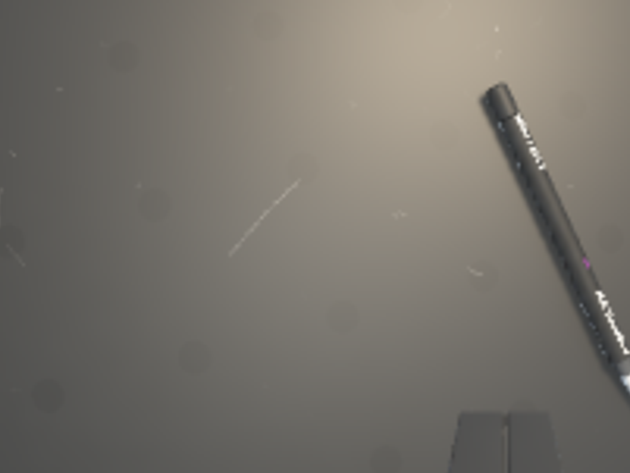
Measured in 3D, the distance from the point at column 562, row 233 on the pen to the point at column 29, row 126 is 18.6 centimetres.
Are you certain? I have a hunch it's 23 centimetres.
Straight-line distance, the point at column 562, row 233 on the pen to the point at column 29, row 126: 18.6 centimetres.
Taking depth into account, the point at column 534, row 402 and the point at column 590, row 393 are 2.2 centimetres apart.
